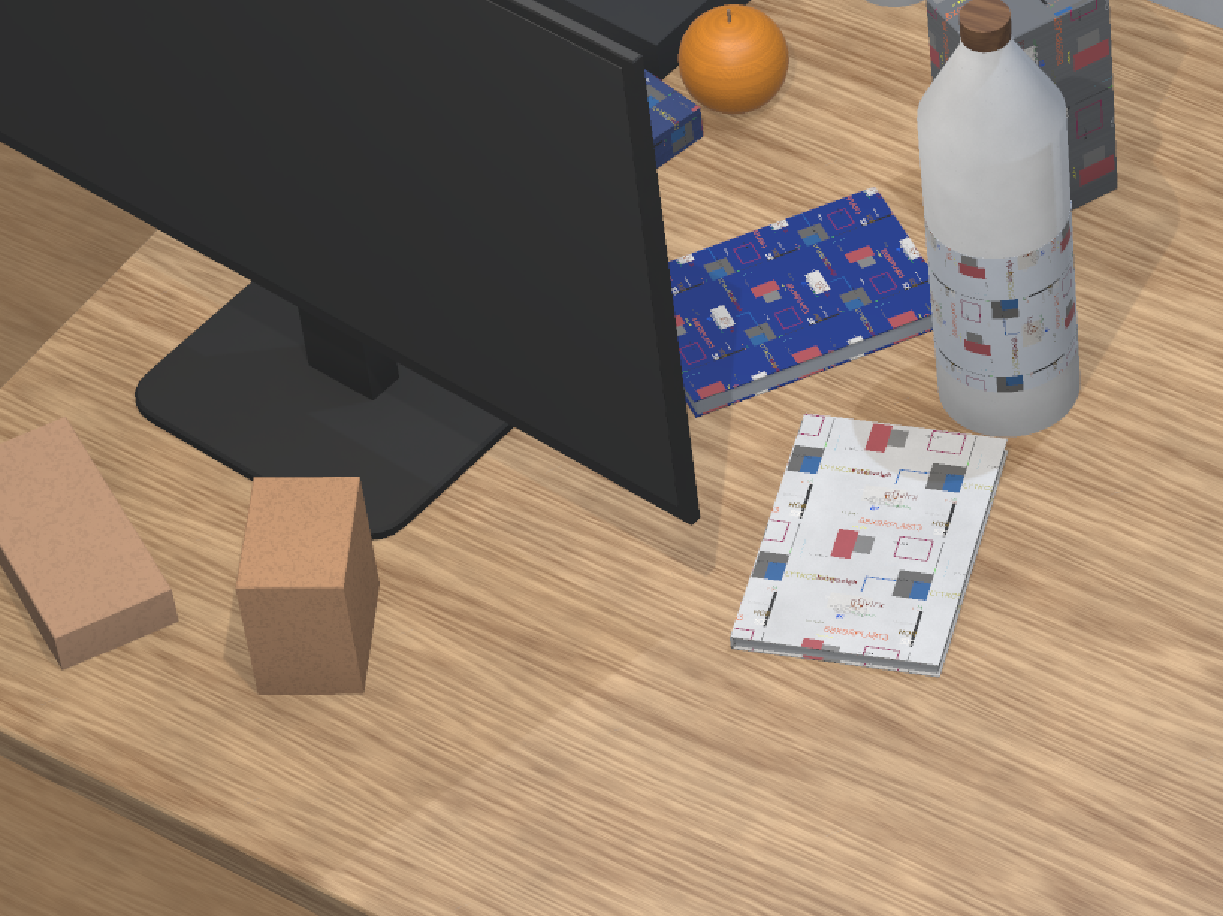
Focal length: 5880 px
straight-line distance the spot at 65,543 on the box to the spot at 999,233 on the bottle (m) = 0.6
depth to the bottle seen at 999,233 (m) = 3.49
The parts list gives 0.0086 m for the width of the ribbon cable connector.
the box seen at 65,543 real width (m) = 0.08
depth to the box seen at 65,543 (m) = 3.61
